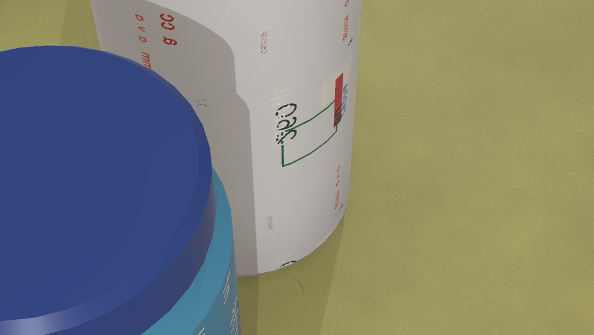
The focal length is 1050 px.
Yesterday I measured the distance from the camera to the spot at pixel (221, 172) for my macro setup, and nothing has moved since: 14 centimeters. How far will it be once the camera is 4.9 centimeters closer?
9.1 centimeters
